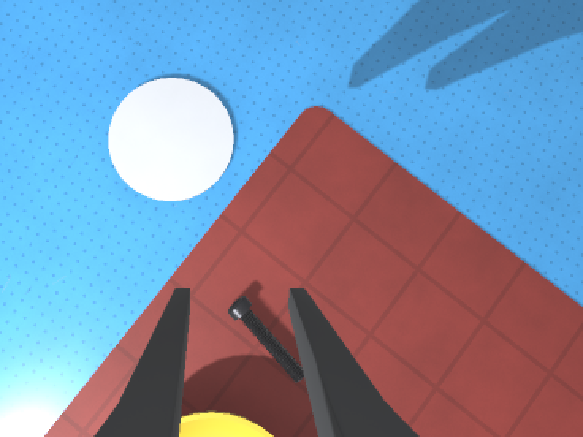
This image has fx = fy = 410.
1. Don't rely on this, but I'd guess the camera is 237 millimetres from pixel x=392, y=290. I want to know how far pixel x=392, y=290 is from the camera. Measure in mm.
301 millimetres.
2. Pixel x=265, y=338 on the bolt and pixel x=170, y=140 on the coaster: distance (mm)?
145 millimetres.
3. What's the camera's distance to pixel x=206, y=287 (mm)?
279 millimetres.
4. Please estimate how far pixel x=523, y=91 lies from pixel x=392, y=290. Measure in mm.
172 millimetres.
